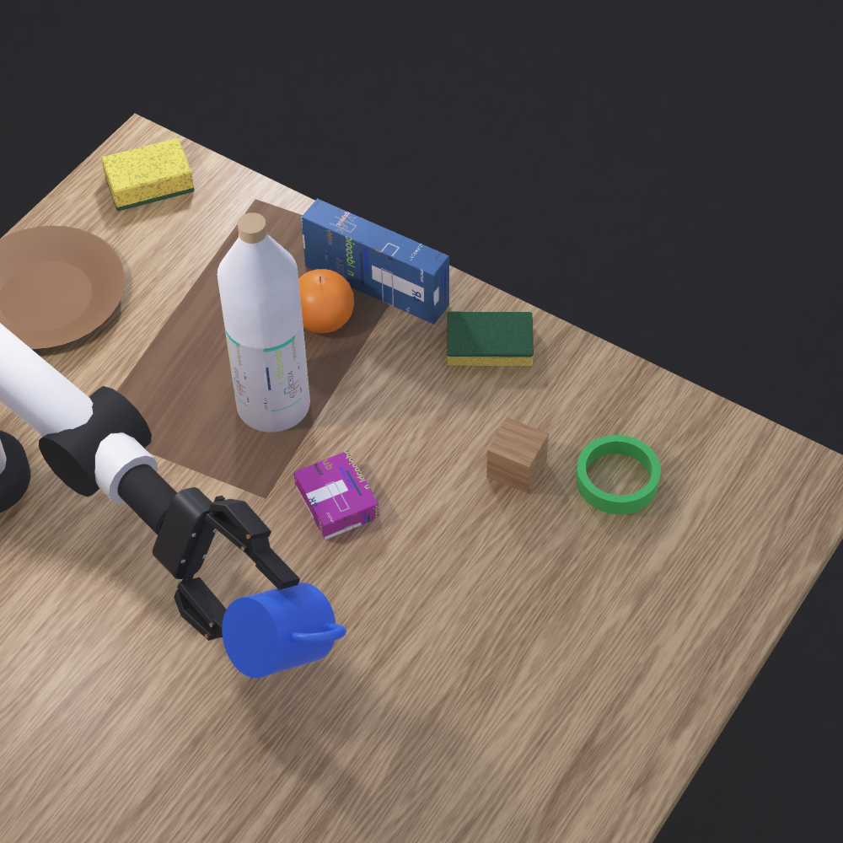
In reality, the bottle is 0.09 metres wide.
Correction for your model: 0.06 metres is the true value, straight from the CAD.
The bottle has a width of 0.06 metres.
